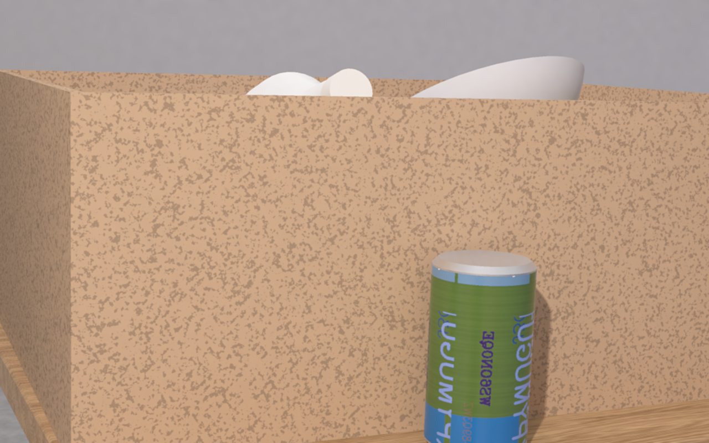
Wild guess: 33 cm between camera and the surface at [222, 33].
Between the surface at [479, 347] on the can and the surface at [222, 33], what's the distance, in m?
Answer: 2.966 m
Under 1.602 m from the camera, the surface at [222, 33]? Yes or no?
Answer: no
